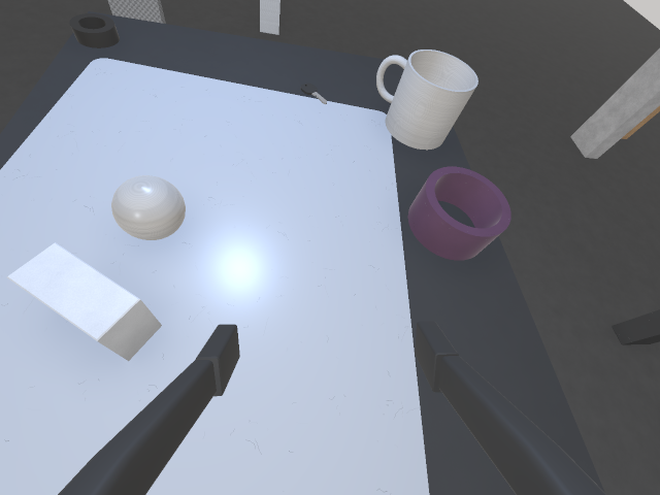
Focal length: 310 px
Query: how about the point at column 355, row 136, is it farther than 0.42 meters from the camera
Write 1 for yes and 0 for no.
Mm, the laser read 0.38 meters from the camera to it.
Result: 0
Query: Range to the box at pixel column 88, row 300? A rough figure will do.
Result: 0.18 meters.
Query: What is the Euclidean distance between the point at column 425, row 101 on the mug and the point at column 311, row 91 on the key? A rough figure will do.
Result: It comes to 0.15 meters.
